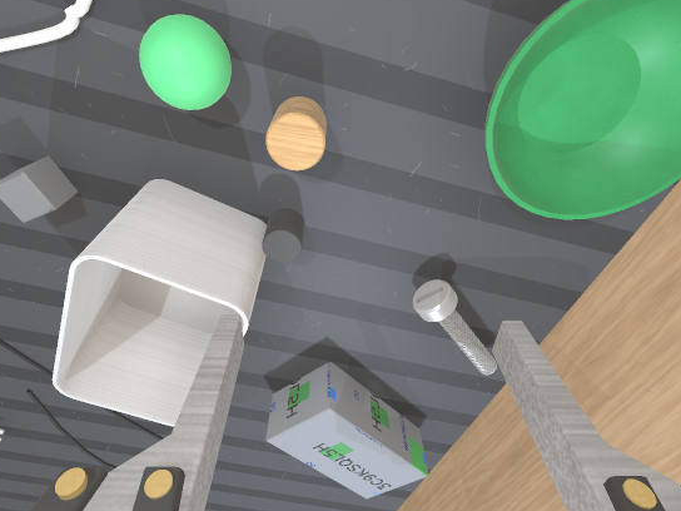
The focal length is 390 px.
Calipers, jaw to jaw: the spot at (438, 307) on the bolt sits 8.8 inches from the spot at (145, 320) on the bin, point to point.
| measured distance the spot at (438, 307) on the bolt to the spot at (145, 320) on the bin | 8.8 inches |
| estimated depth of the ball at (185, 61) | 6.5 inches |
